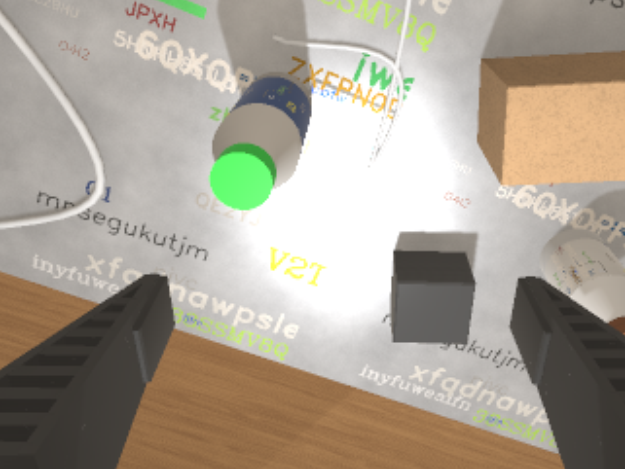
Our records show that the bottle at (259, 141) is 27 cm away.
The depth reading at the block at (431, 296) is 38.6 cm.
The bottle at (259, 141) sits 27 cm from the camera.
